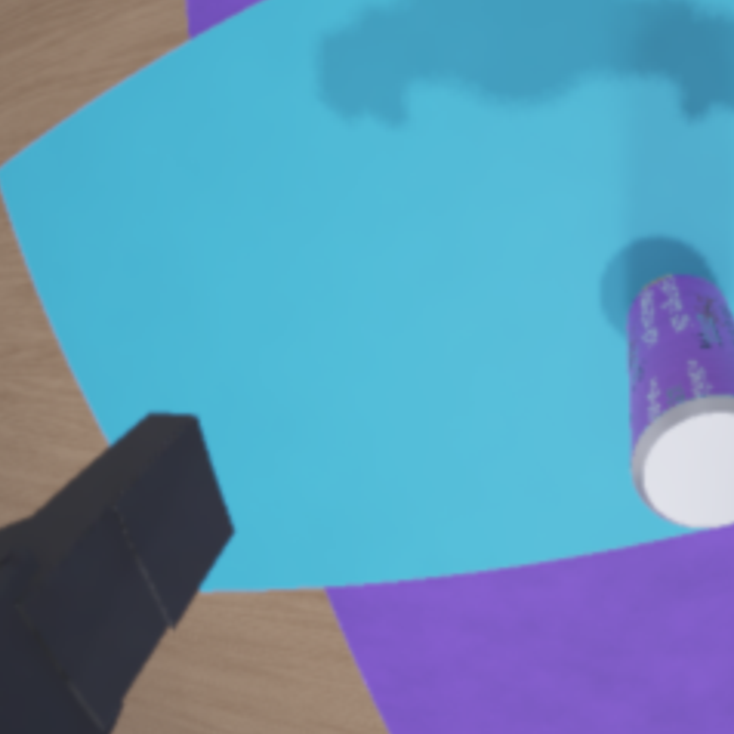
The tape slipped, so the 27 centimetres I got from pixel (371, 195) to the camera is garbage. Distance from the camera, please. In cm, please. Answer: 32.4 centimetres
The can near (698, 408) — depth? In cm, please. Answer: 17.7 centimetres
